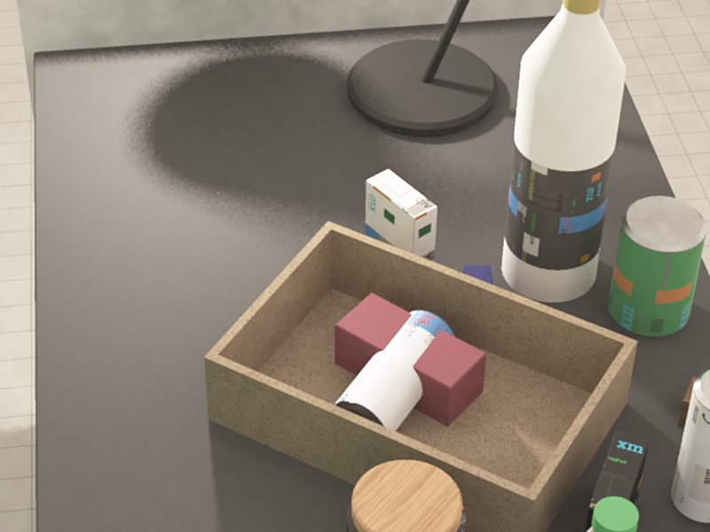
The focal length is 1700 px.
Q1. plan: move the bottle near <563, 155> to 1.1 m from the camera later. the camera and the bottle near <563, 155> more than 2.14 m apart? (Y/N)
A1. N

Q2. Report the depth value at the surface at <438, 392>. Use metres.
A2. About 1.42 m

